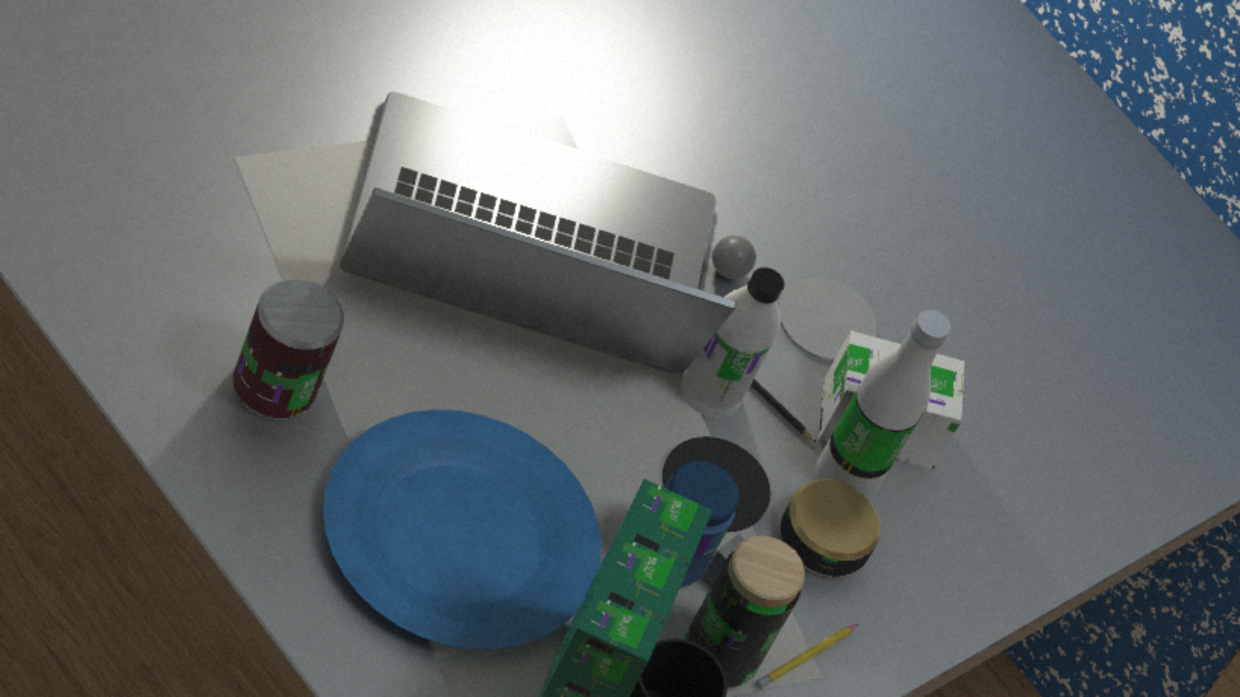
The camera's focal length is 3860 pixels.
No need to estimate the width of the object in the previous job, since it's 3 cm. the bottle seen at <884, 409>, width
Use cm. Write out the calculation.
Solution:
Depth: about 335.7 cm
Edges: (859, 385), (917, 417)
Apparent size = sqrt((917 - 859)^2 + (417 - 385)^2) = 66 px
Physical size = depth * apparent size / focal length = 335.7 * 66 / 3860 = 5.7 cm
